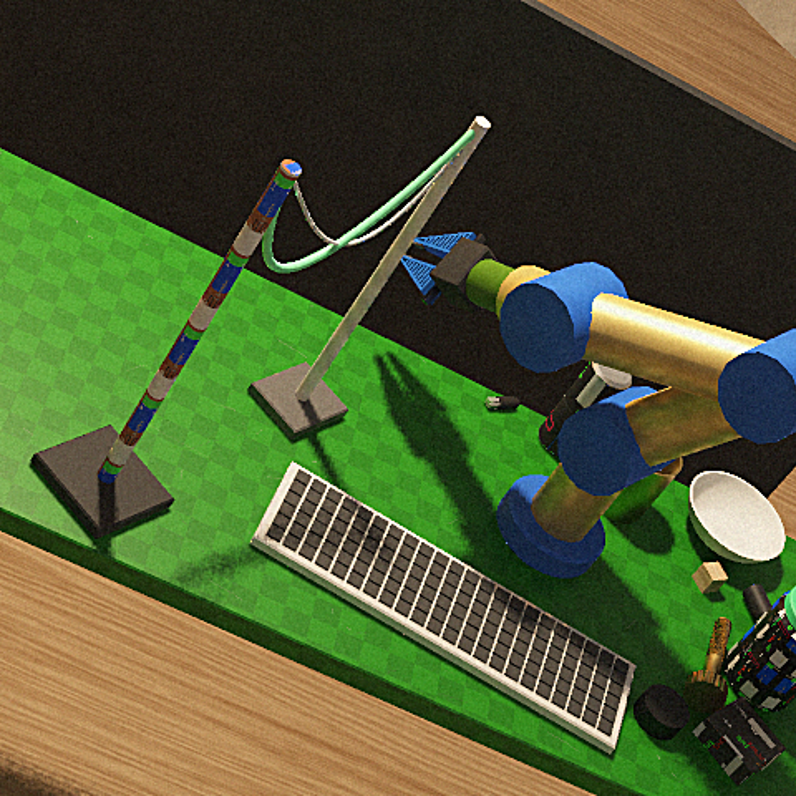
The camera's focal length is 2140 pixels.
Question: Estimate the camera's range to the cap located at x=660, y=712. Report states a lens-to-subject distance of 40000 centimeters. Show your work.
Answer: 40000 centimeters can't be right, so I'll go by the picture.
True size ≈ 5.4 cm
Edges: (642, 694), (678, 730)
Size in pixels = √((678 − 642)² + (730 − 694)²) = 51 px
Distance from the camera = focal length × true size / size in pixels = 2140 × 5.4 / 51 = 226.6 cm
